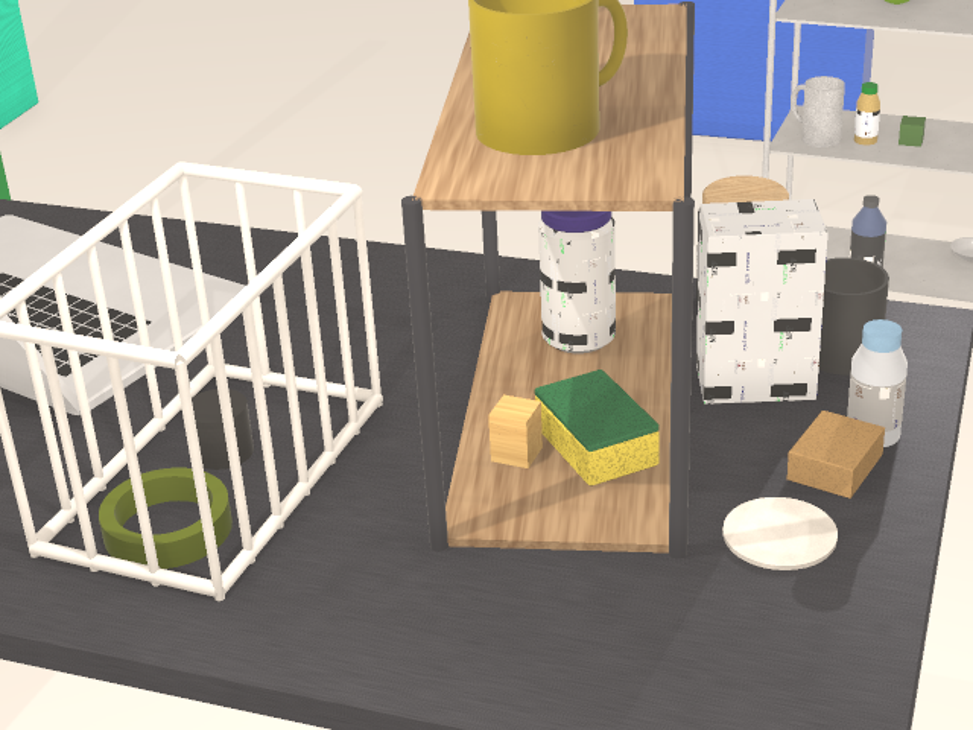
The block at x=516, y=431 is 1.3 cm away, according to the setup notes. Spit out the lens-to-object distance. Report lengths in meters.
It looks closer to 1.3 m, so I'd double-check that 1.3 cm.

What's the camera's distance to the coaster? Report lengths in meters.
1.2 m.

